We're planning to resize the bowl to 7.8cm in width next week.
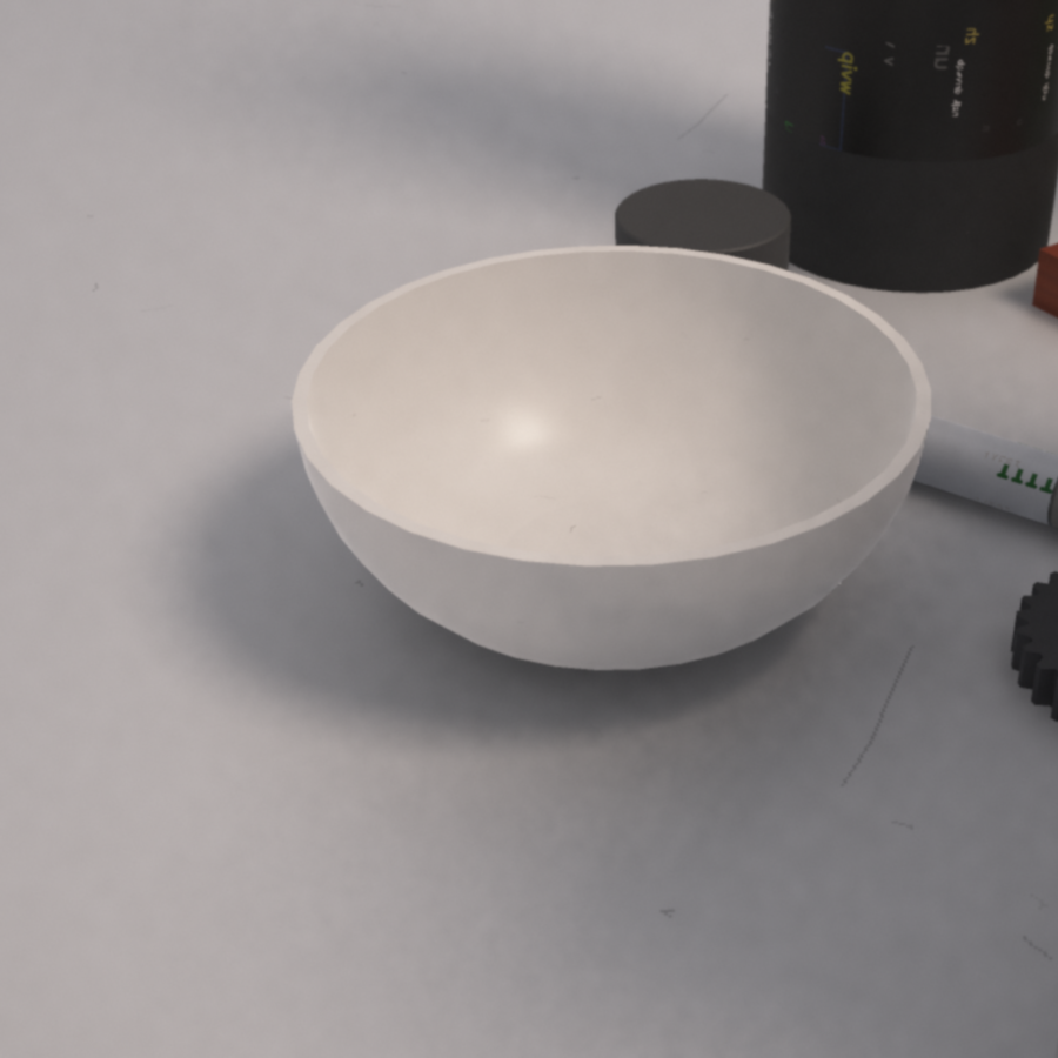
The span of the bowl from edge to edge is 11.9cm.
